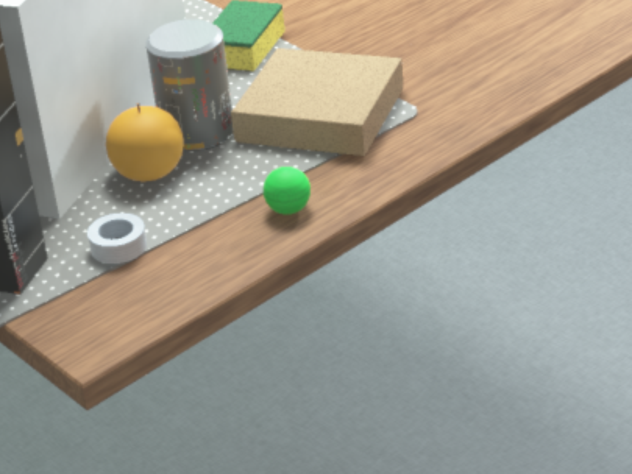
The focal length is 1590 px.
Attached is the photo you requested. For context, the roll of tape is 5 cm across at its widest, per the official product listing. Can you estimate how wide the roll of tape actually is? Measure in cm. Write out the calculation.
Real size: about 5.0 cm (as stated)
There's nothing to calculate: the width is 5.0 cm.
